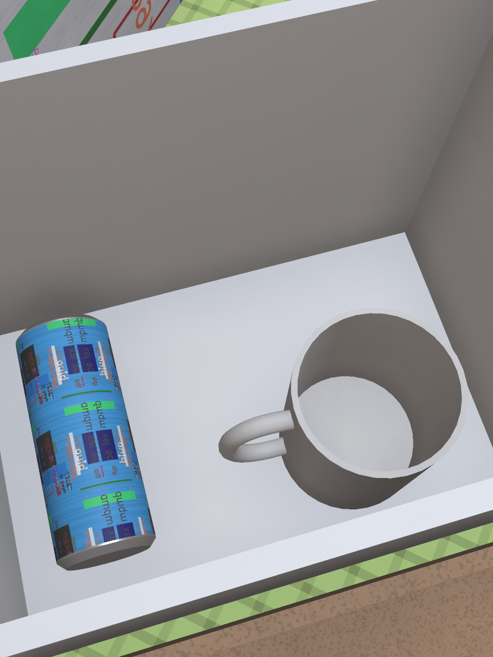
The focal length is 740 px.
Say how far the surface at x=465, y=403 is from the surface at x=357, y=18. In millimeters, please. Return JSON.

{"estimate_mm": 175}

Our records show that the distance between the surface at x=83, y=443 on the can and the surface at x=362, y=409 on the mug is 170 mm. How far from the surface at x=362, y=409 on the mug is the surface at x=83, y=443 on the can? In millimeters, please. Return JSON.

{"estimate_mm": 170}

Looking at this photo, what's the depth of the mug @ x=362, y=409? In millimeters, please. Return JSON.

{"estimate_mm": 458}

